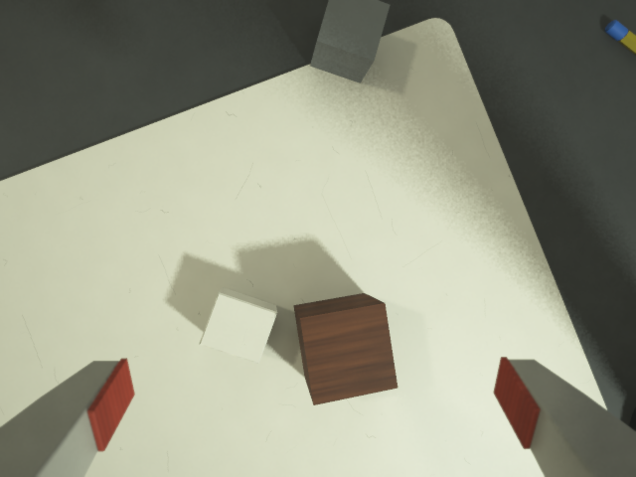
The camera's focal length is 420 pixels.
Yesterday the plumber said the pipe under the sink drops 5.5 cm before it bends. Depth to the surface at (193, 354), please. about 27.2 cm
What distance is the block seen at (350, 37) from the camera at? about 25.1 cm
